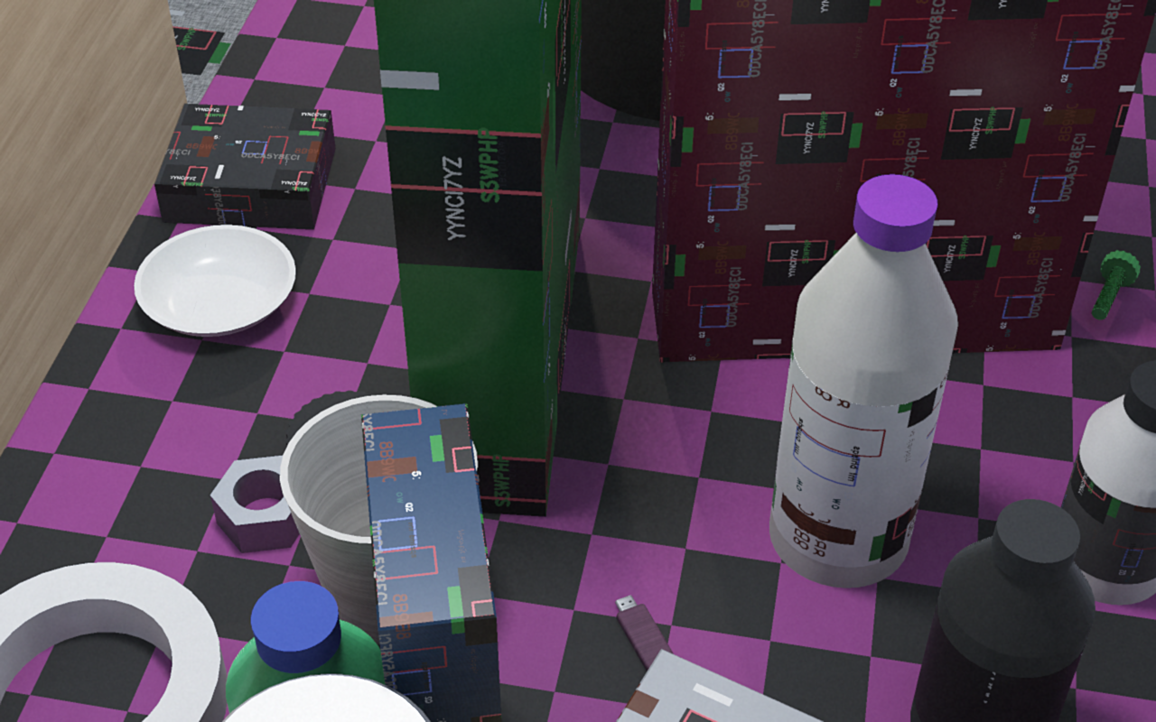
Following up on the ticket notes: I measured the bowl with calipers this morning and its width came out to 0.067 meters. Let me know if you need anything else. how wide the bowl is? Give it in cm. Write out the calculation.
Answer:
Actual size ≈ 6.7 cm (your figure)
There's nothing to calculate: the width is 6.7 cm.
